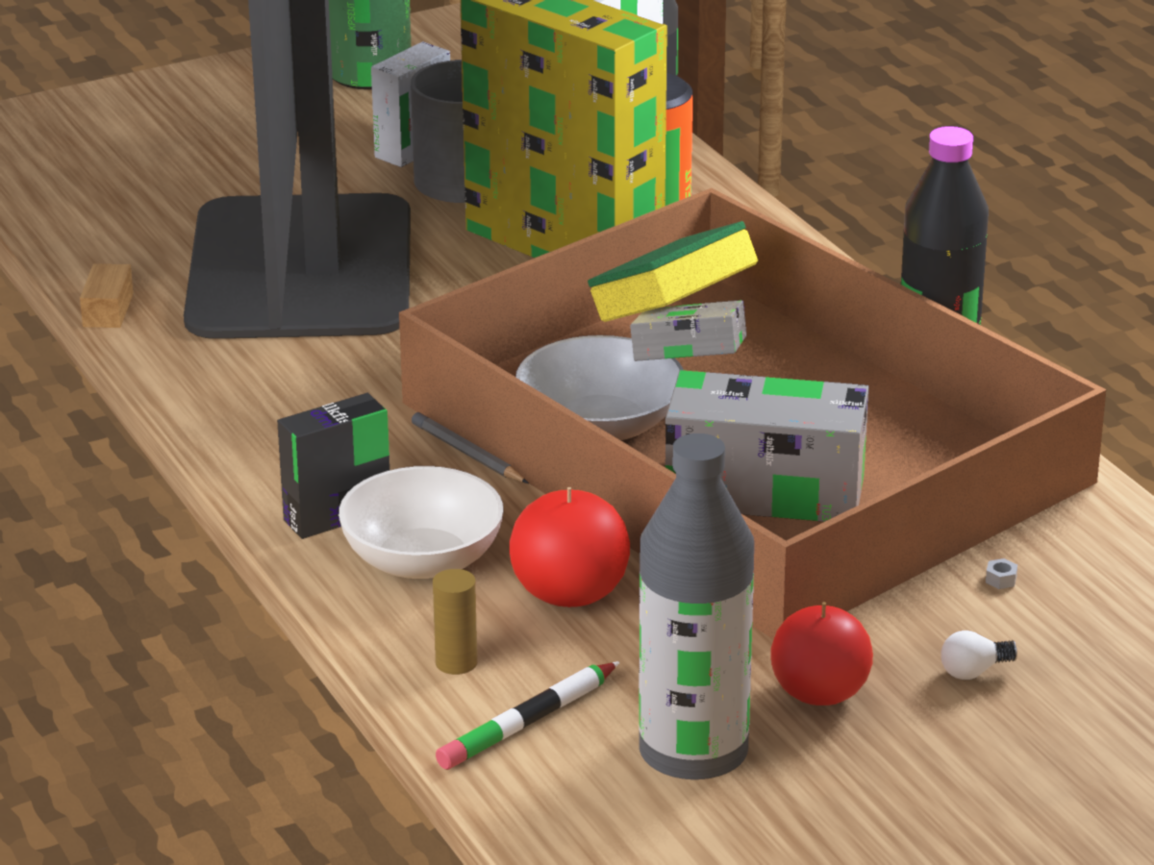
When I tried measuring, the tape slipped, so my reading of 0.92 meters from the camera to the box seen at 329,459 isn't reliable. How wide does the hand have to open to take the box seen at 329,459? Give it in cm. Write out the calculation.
Depth ≈ 213.8 cm
Edge pixels: (280, 469), (388, 462)
Apparent span = sqrt((388 - 280)^2 + (469 - 462)^2) = 108 px
Focal length ≈ 3170 px
True span = depth * apparent span / focal length = 213.8 * 108 / 3170 = 7.3 cm
